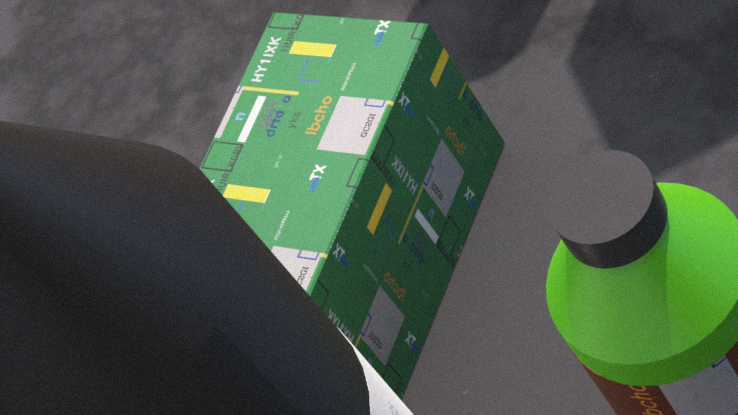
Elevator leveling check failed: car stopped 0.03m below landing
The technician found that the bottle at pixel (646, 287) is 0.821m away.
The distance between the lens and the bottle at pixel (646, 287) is 0.821m.
